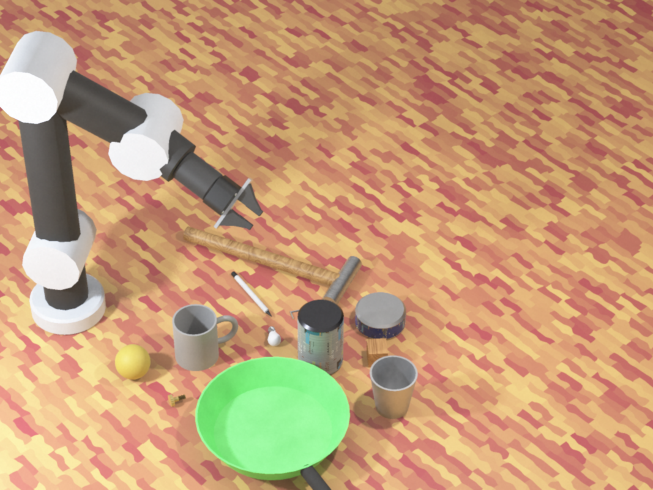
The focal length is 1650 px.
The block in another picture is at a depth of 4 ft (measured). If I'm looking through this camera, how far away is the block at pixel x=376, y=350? Roughly 8.8 ft.
